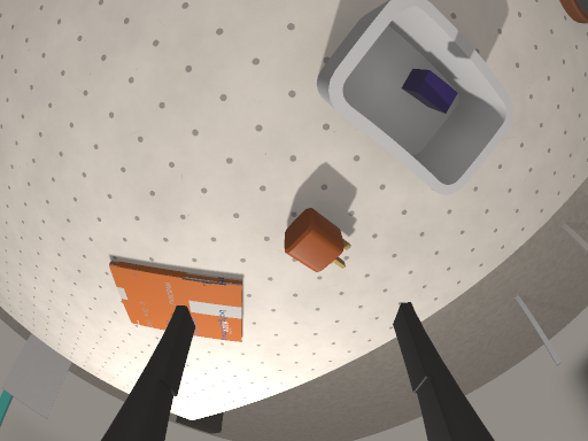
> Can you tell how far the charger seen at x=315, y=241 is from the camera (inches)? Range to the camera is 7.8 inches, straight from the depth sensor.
7.8 inches
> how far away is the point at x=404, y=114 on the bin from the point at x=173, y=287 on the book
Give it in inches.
~10.3 inches
